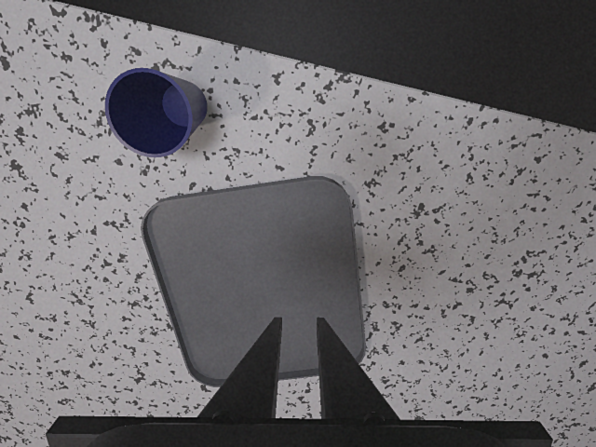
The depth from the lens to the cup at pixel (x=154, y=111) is 36.6 cm.
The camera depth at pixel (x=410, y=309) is 48.6 cm.
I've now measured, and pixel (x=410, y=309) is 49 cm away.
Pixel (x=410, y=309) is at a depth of 49 cm.
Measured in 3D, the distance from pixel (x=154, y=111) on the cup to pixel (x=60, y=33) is 12 cm.
